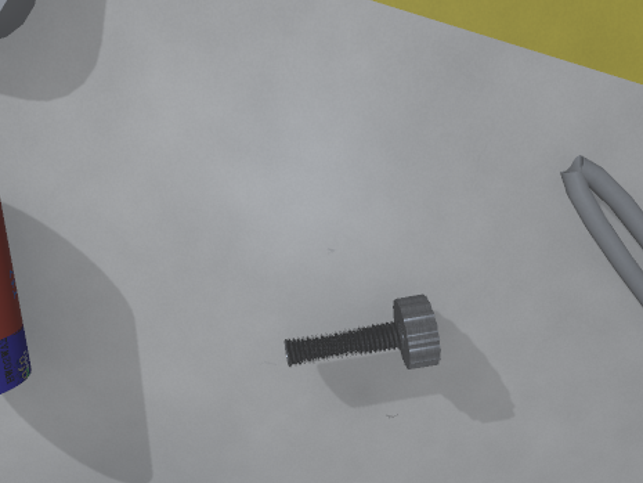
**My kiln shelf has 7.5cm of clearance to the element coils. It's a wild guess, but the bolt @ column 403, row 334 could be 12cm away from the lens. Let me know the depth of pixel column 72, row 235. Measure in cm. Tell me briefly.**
The range from the camera to pixel column 72, row 235 is 16 cm.

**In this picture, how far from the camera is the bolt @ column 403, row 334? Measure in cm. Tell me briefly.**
The distance between the lens and the bolt @ column 403, row 334 is 15.6 cm.

